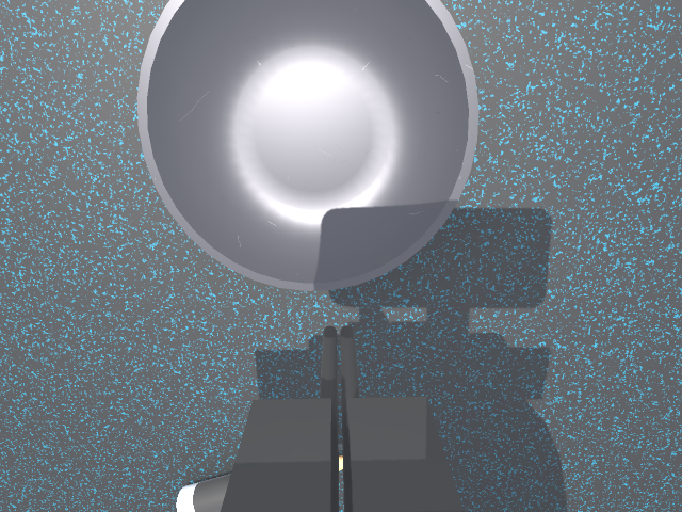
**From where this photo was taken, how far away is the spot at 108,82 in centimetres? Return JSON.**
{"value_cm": 14.3}

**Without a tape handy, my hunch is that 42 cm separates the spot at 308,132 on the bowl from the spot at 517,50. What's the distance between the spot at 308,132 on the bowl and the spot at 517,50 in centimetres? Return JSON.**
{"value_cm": 7.6}

